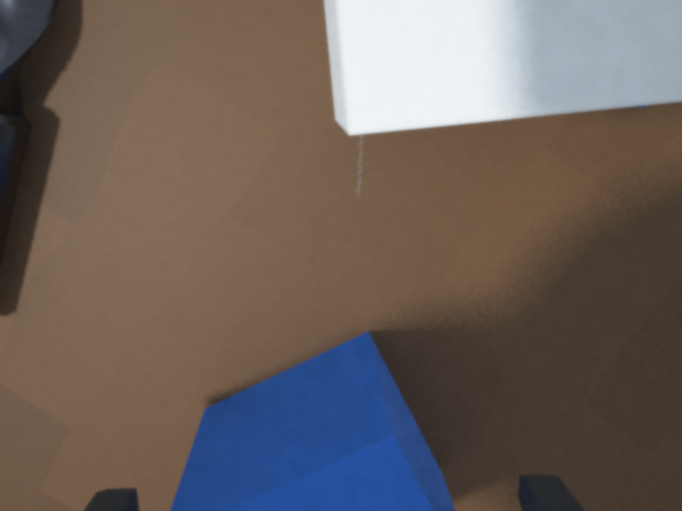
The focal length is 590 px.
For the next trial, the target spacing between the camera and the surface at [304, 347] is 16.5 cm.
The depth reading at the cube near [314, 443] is 9 cm.
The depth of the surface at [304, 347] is 12 cm.
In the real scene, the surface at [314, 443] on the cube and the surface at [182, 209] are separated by 5 cm, point to point.
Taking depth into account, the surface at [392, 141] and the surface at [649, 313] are 6.5 cm apart.
